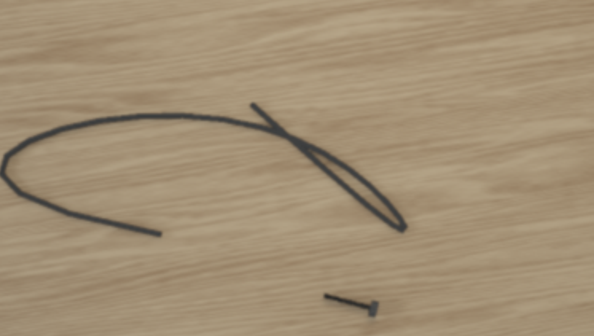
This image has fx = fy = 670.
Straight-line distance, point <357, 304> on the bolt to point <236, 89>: 14 cm.
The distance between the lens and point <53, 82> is 38 cm.
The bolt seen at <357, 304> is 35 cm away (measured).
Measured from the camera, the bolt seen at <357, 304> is 35 cm away.
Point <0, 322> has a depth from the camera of 37 cm.
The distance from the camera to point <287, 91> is 36 cm.
